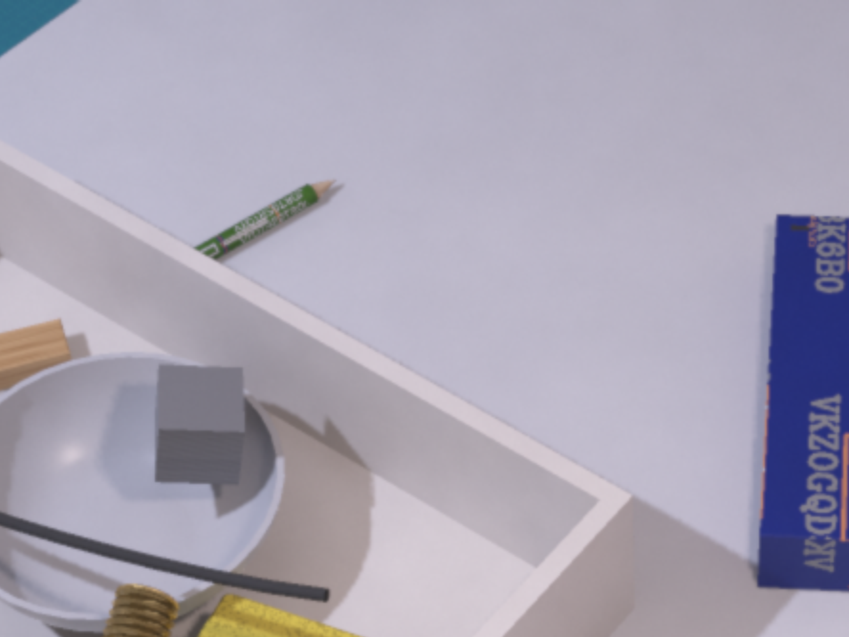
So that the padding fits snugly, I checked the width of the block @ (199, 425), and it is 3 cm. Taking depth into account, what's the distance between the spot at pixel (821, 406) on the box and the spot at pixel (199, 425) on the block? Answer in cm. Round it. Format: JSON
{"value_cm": 22}
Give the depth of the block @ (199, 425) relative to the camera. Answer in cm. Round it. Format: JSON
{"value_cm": 97}
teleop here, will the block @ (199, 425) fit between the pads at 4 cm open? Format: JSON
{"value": true}
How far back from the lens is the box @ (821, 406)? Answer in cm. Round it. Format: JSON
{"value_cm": 101}
